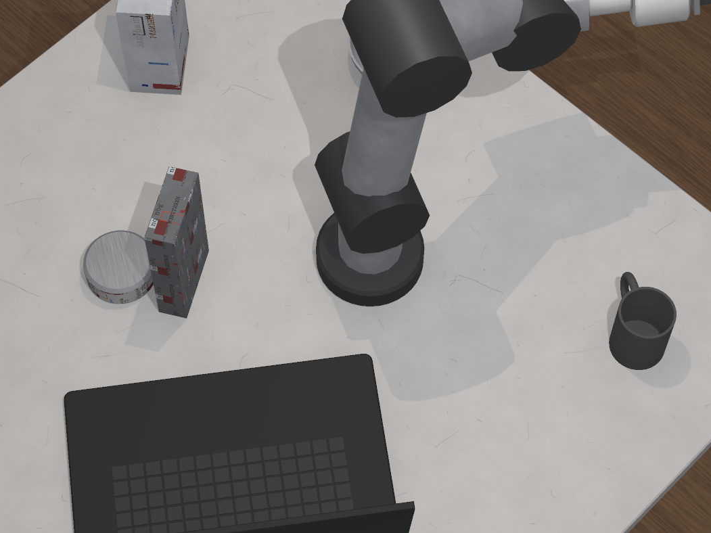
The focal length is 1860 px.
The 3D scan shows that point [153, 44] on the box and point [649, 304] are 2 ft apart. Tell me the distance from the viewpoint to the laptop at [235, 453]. 6 ft
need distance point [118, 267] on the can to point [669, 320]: 2 ft
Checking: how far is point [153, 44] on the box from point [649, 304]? 2 ft
